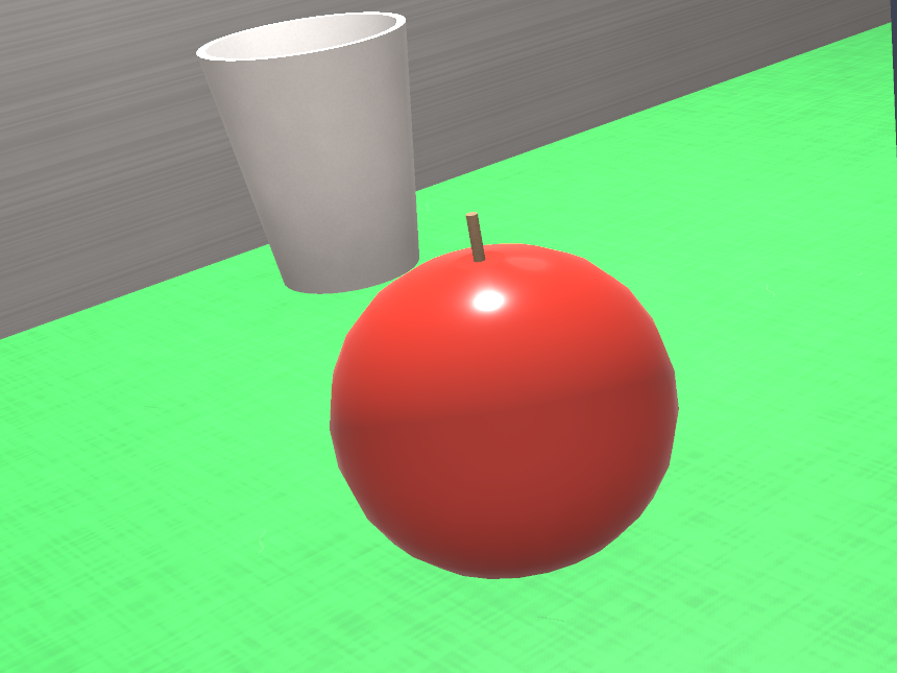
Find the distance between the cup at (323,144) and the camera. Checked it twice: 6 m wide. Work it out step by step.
6 m can't be right, so I'll go by the picture.
Physical size ≈ 5.9 cm
Endpoints: (240, 167), (412, 142)
Size in the image = √((412 − 240)² + (167 − 142)²) = 174 px
Focal length ≈ 1440 px
Distance from the camera = focal length × physical size ÷ size in the image = 1440 × 5.9 ÷ 174 = 48.8 cm
